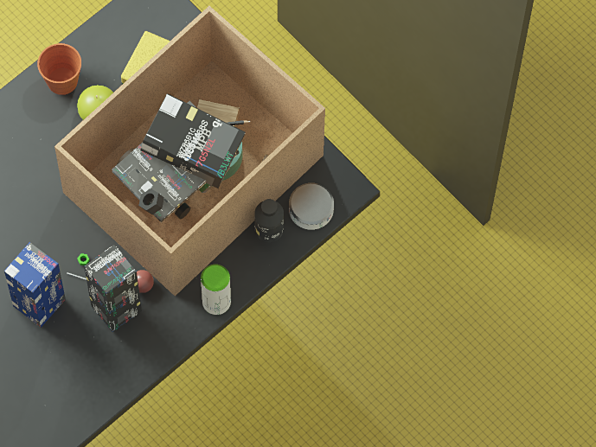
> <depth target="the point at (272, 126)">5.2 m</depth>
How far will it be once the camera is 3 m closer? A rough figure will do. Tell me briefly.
That would be 2.2 m.
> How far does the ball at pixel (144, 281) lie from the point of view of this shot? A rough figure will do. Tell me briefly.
The camera is 5 m from the ball at pixel (144, 281).
